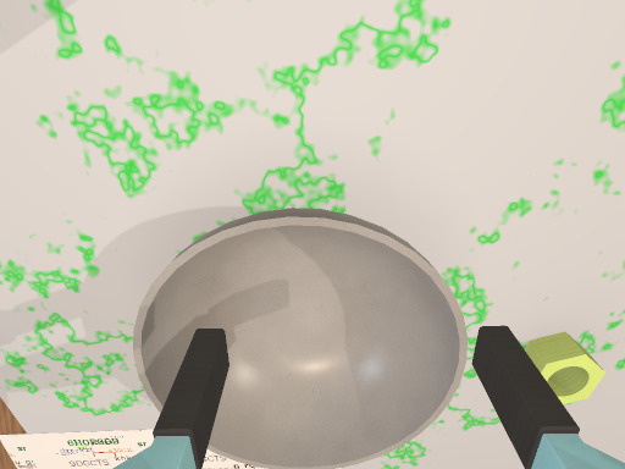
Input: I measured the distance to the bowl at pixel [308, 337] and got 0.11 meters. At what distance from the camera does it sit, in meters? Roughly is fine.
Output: 0.11
